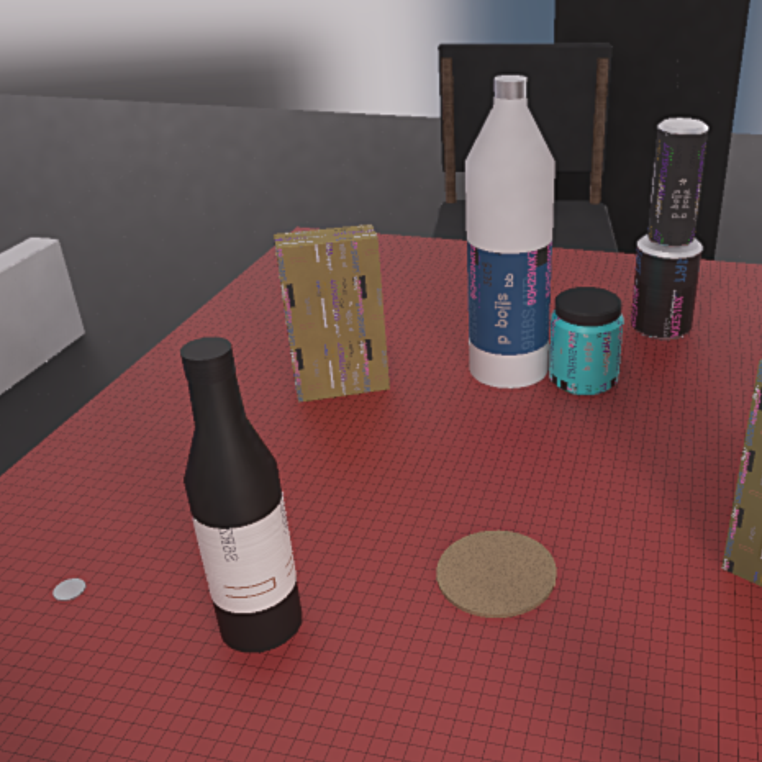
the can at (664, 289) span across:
6.9 cm
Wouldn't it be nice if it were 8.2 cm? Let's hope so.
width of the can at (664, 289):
6.9 cm
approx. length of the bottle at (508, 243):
31.5 cm
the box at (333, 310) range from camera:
85.6 cm
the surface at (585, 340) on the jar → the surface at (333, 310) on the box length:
25.6 cm
